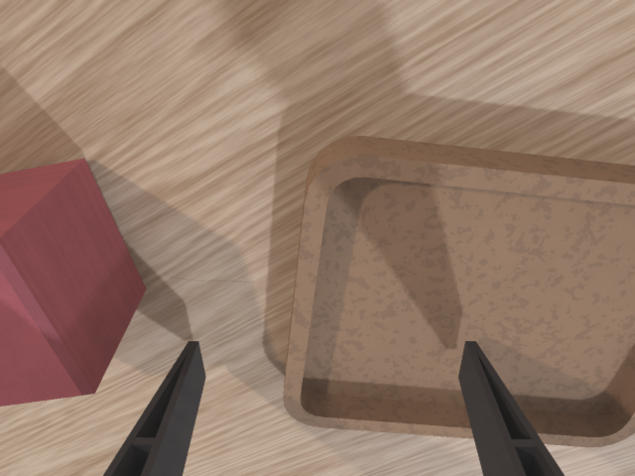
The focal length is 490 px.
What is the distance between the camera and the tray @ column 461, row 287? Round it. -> 0.12 m
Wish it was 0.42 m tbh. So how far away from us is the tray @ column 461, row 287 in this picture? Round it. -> 0.12 m
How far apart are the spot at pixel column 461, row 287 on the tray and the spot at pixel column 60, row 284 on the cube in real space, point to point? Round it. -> 0.09 m
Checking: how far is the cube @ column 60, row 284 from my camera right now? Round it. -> 0.09 m
